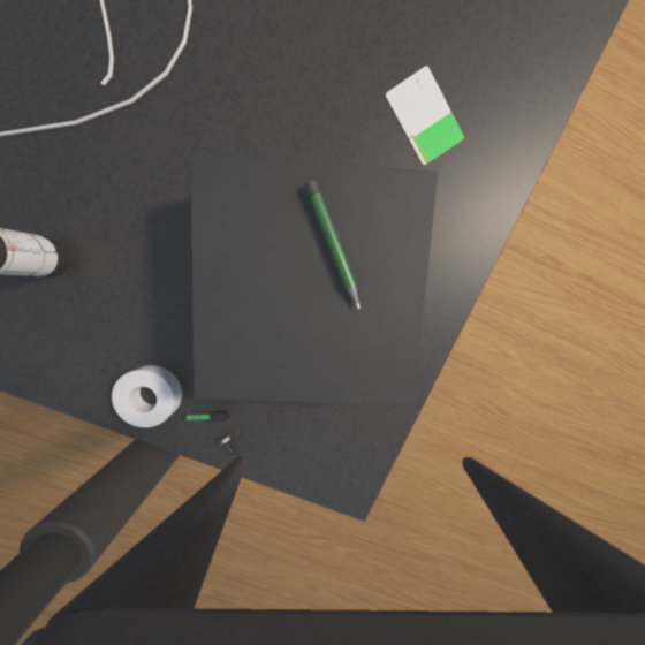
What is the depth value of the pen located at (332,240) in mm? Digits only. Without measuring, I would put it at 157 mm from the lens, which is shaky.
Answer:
213
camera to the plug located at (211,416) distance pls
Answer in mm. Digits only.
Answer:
313
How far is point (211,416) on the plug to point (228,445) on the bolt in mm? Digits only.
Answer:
45
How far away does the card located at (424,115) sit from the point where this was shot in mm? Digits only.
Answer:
287
